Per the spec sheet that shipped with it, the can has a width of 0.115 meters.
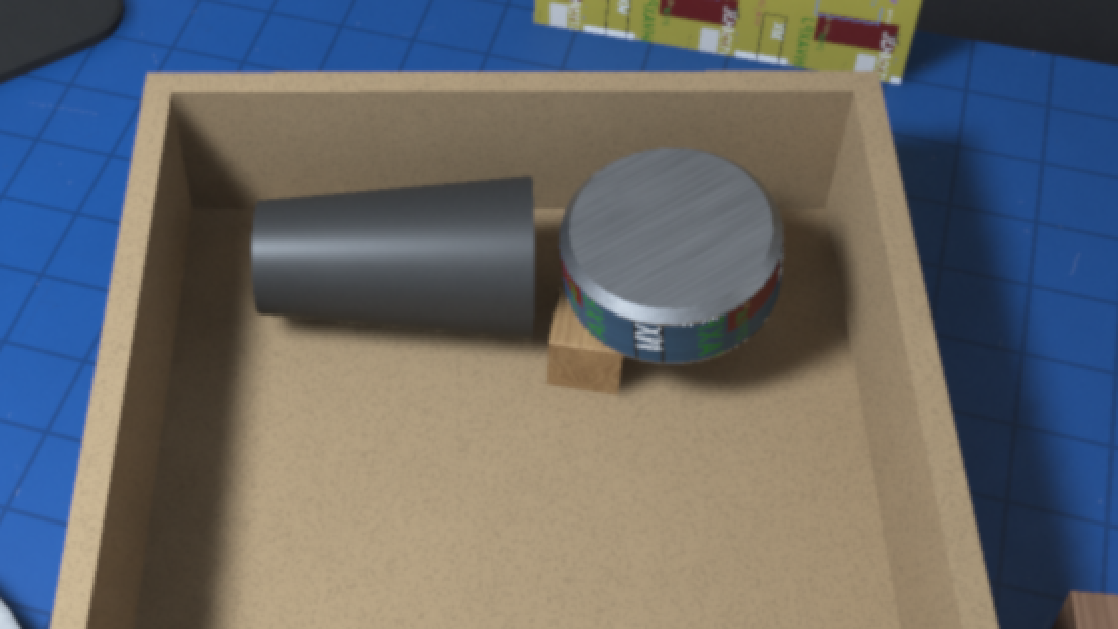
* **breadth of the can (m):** 0.115
